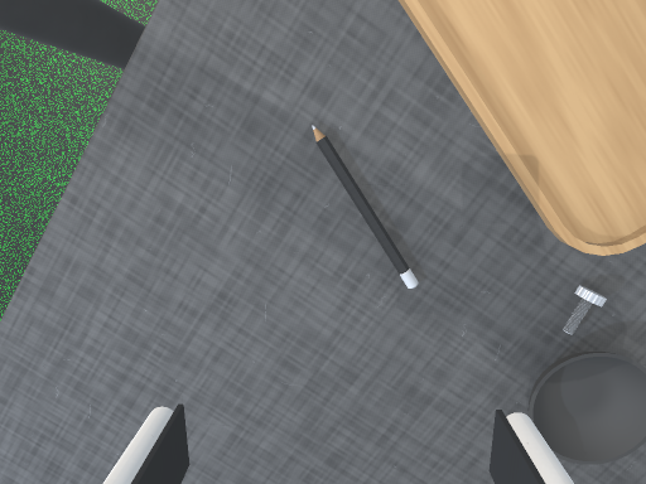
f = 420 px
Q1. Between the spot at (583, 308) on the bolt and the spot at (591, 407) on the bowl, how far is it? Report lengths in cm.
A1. 9 centimeters.

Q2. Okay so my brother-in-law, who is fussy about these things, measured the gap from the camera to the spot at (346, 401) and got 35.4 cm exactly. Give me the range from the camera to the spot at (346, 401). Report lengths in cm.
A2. 35.4 centimeters.

